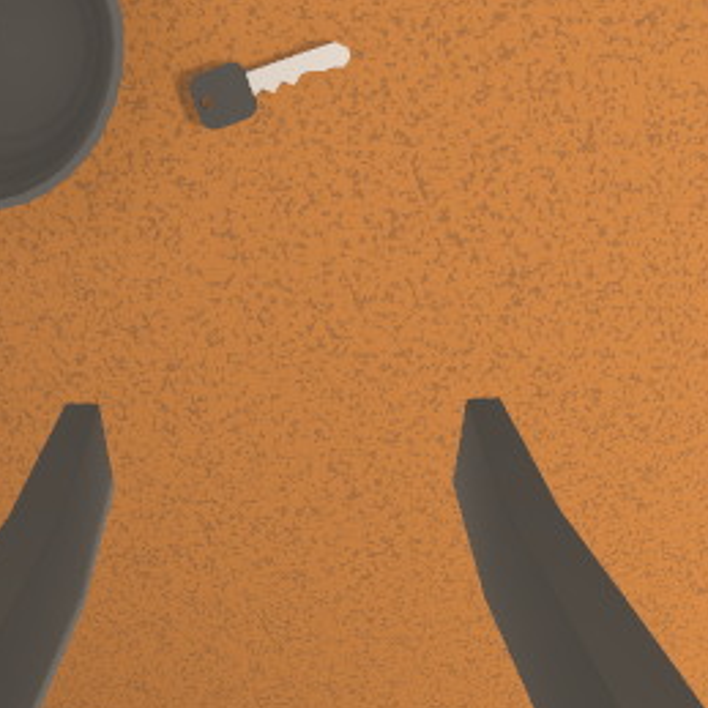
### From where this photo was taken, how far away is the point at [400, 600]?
30.2 cm

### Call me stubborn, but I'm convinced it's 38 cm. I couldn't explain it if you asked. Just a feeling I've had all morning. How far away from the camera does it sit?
30.2 cm

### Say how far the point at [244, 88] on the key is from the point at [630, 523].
23 cm

